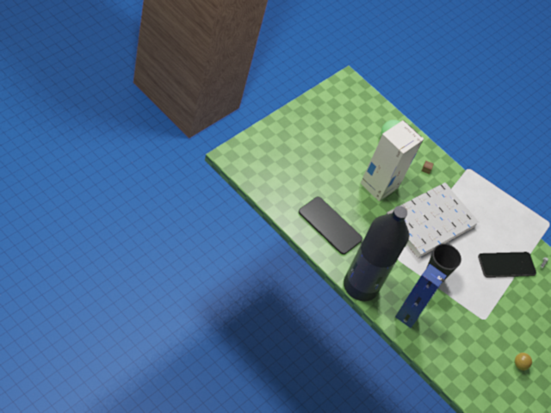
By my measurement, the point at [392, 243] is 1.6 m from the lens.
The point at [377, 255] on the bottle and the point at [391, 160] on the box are 0.2 m apart.
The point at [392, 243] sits 1.6 m from the camera.
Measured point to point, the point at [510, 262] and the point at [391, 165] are 0.3 m apart.
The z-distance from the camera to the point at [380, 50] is 3 m.
